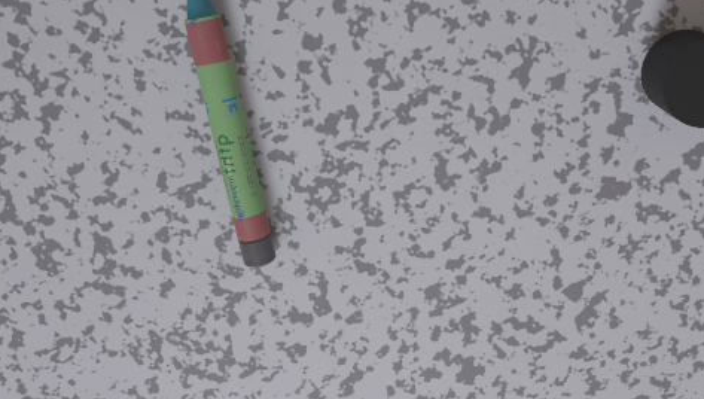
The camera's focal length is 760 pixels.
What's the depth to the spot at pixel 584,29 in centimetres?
The spot at pixel 584,29 sits about 28.4 cm away.
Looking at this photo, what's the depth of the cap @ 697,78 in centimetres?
About 26.2 cm.
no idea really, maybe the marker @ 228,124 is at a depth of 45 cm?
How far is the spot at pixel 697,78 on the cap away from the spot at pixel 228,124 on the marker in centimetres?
The distance is about 17.4 cm.
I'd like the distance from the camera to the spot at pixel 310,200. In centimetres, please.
Roughly 31.4 cm.
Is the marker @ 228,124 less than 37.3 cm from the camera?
yes
